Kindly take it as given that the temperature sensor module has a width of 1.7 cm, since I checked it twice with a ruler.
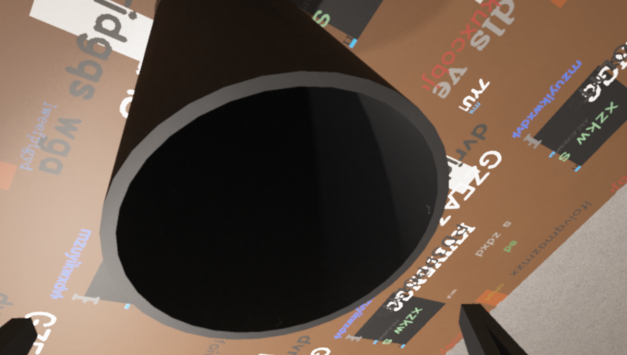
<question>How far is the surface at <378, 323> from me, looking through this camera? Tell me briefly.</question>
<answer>Looks like 36 cm.</answer>
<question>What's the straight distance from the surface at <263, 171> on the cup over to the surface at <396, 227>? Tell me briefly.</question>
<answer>Approximately 6.1 cm.</answer>
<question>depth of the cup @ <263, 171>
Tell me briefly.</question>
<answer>Estimated at 17.8 cm.</answer>
